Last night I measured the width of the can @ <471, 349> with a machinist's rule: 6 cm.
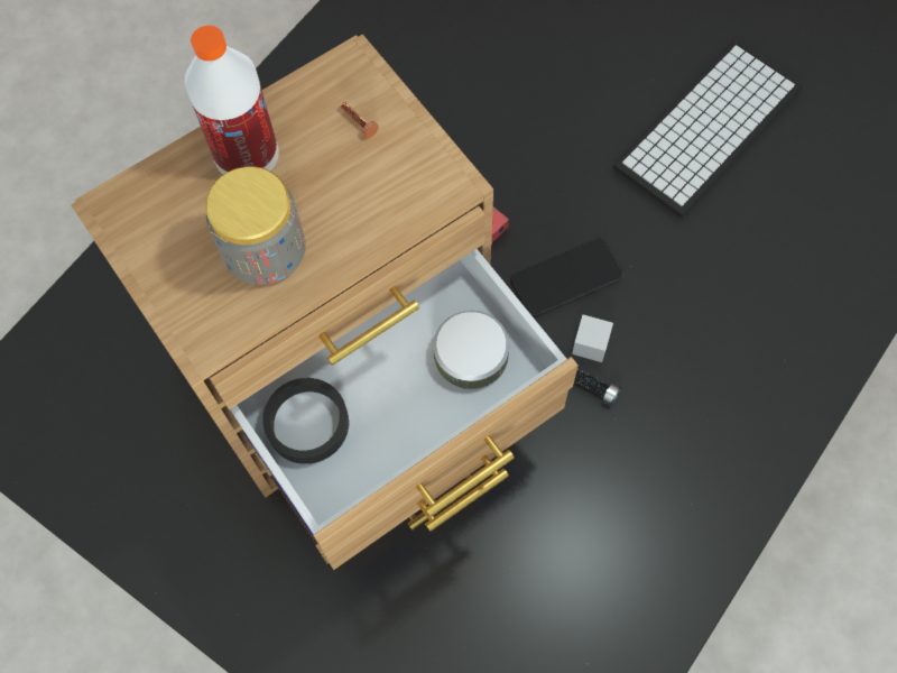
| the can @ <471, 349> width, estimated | 6 cm. |
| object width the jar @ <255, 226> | 5.9 cm. |
